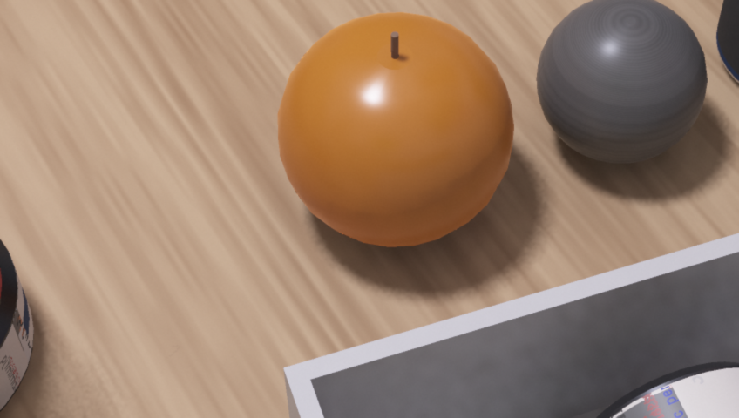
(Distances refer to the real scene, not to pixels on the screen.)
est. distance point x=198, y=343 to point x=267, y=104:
11 cm
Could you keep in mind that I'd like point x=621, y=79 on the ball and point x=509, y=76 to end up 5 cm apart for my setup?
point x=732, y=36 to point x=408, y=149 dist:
15 cm
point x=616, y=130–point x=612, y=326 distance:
9 cm
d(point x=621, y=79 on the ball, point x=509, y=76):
8 cm
